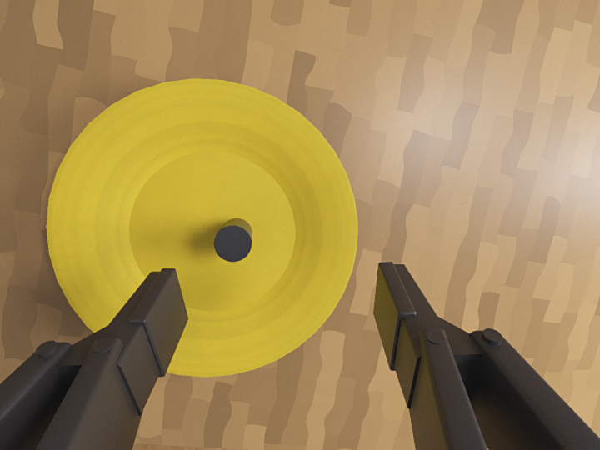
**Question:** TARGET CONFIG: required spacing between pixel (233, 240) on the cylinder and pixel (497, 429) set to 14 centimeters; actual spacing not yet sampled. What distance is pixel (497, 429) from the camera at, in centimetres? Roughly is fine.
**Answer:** 8

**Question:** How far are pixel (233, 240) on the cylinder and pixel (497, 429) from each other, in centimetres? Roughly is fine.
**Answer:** 15

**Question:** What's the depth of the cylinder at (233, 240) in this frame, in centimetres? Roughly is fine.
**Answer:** 20

